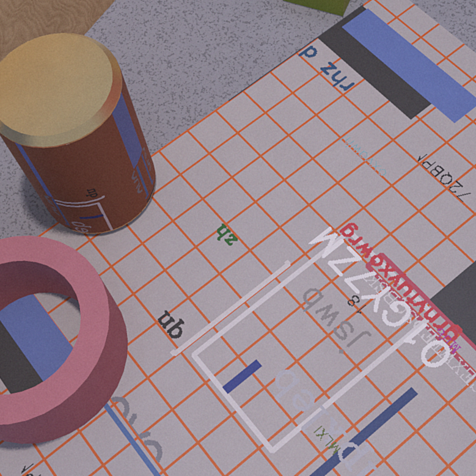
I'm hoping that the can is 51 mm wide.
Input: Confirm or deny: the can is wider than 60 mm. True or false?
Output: True
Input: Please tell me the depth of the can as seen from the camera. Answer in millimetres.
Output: 407
